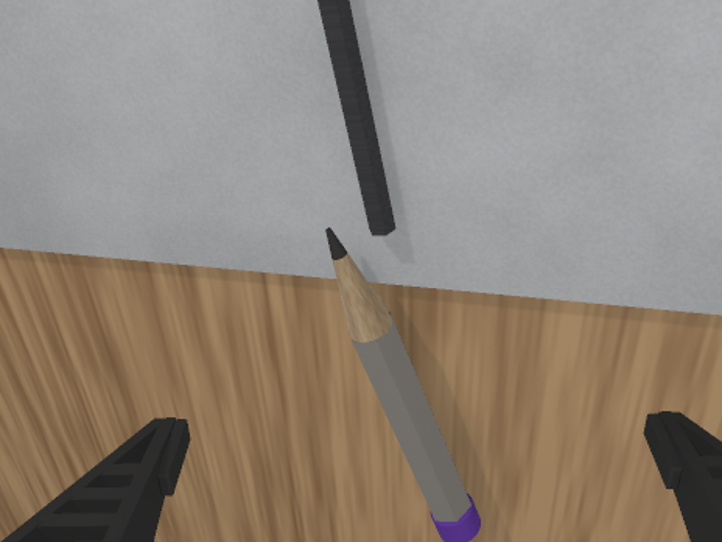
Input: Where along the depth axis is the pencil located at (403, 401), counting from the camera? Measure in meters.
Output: 0.163
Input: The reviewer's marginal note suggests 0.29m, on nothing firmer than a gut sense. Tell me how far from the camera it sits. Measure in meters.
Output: 0.163
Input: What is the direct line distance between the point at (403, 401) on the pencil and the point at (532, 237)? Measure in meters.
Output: 0.046
